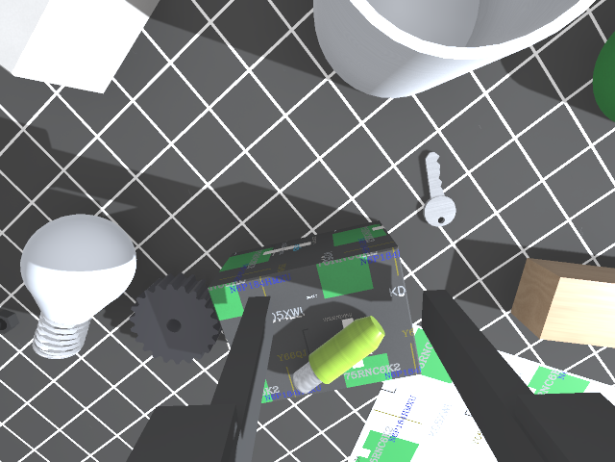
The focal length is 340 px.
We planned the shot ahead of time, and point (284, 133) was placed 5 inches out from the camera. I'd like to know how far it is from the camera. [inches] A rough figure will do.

The camera is 5 inches from point (284, 133).

